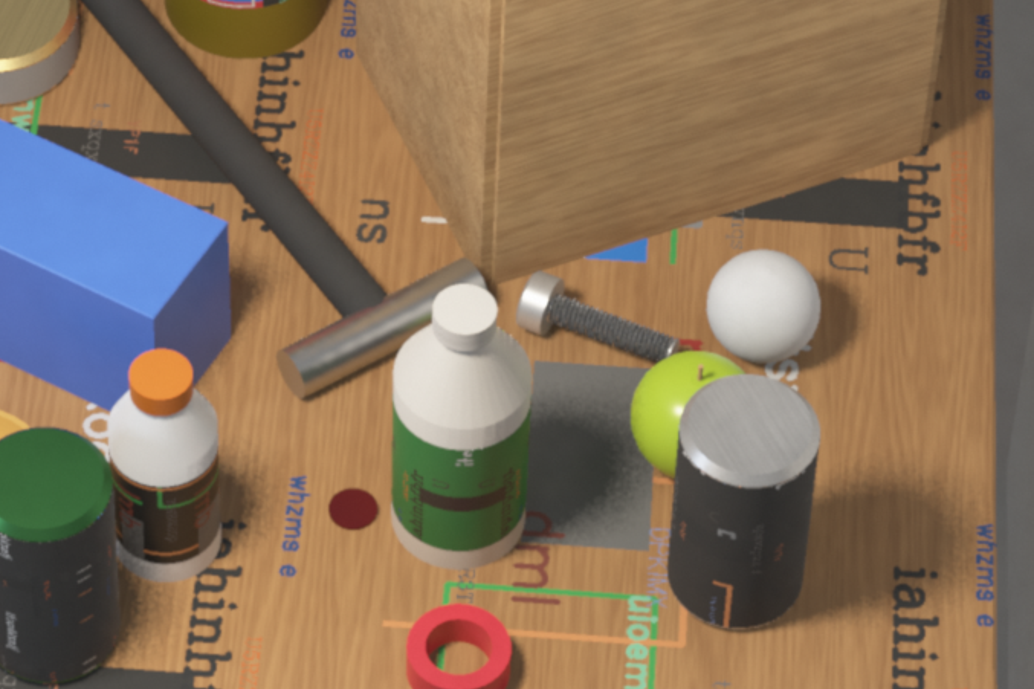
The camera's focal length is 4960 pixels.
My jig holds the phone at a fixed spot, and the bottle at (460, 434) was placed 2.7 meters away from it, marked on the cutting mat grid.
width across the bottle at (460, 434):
0.07 meters
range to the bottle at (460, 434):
2.7 meters
